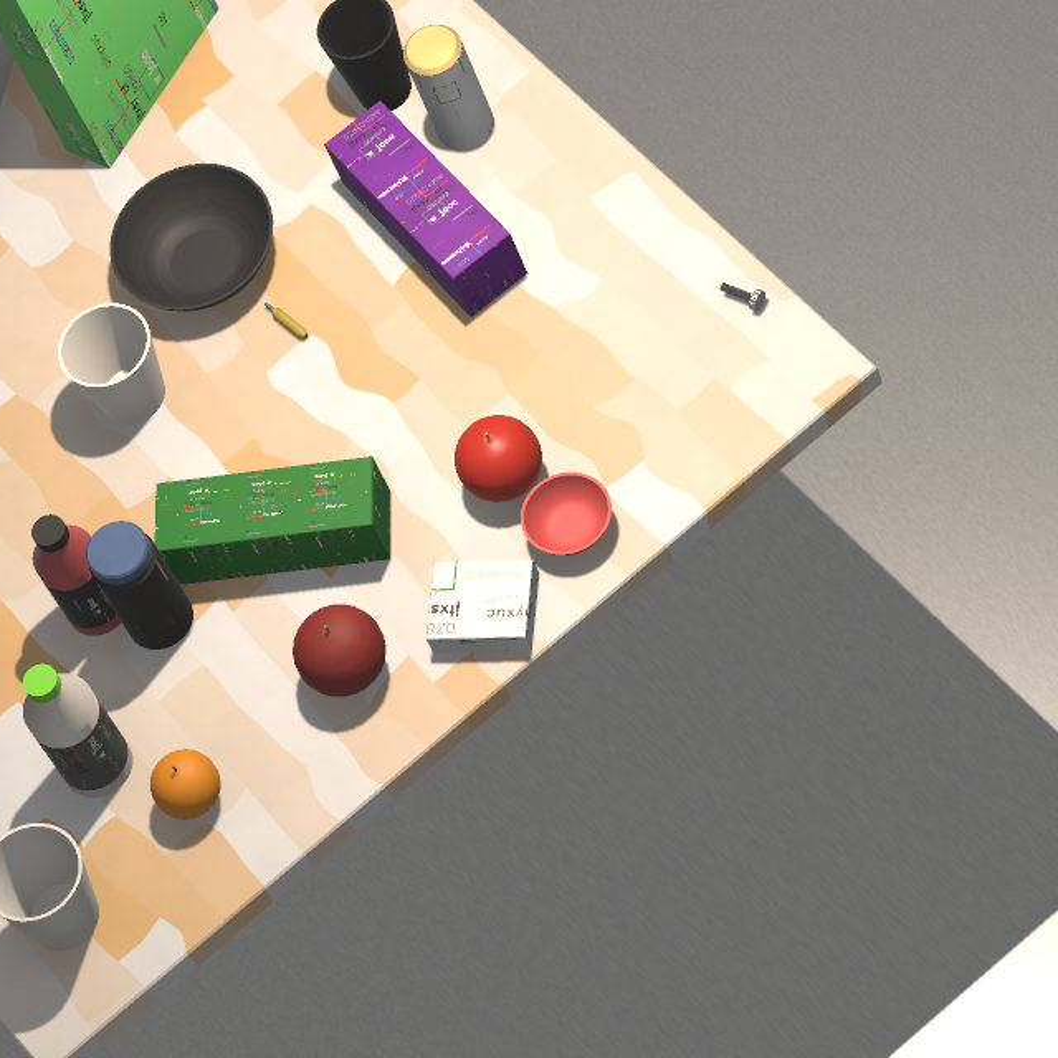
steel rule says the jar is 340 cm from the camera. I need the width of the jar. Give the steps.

Distance from the camera = 340.0 cm (given)
Endpoints: (109, 604), (168, 566)
Apparent size = √((168 - 109)² + (604 - 566)²) = 70 px
Focal length ≈ 5120 px
Actual size = distance from the camera × apparent size / focal length = 340.0 × 70 / 5120 = 4.6 cm
